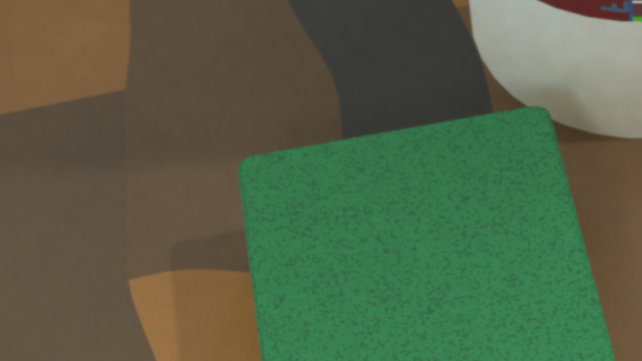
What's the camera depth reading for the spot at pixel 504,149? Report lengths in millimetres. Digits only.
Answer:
440
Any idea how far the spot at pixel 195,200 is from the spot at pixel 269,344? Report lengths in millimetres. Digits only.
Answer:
75
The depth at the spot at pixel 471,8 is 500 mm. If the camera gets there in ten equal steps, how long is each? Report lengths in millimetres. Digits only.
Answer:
50
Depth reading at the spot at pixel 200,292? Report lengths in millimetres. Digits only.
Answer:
468
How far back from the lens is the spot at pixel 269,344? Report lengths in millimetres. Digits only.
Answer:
419
